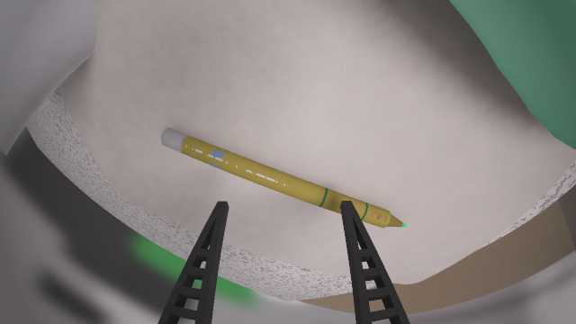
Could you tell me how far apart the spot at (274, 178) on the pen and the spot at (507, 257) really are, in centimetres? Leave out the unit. 276.4
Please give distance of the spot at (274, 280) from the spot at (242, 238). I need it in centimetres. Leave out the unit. 14.2
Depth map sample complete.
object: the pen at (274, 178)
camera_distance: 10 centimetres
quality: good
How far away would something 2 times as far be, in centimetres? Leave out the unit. 20
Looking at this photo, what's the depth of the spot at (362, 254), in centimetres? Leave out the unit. 7.2
